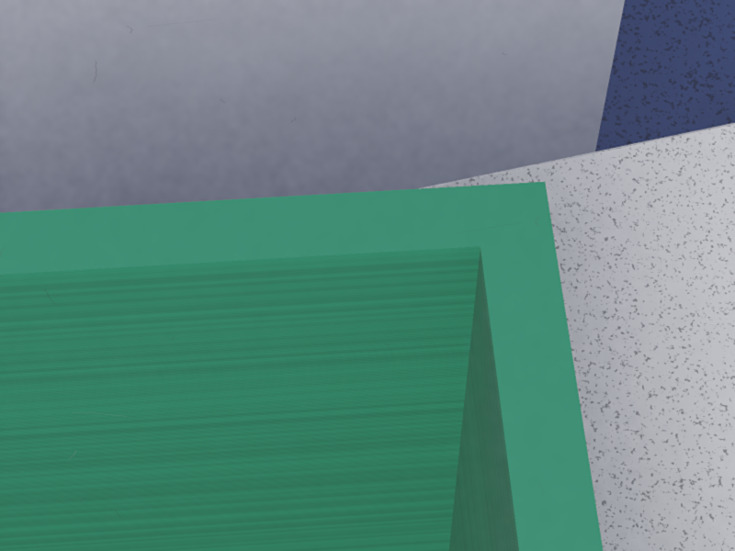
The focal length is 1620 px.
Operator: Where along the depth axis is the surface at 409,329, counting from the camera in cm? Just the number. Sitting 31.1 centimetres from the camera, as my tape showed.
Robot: 31.1
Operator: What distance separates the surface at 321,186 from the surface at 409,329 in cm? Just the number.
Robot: 74.9
